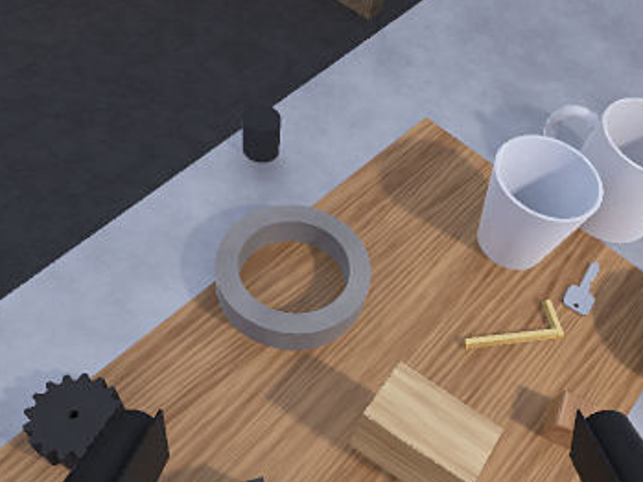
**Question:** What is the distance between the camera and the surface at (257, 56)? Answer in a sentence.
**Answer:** The camera is 1.76 m from the surface at (257, 56).

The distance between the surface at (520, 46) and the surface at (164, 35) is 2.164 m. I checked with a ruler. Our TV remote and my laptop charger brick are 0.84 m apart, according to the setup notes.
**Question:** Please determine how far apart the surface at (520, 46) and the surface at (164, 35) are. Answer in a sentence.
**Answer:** It's 2.164 m, as stated.

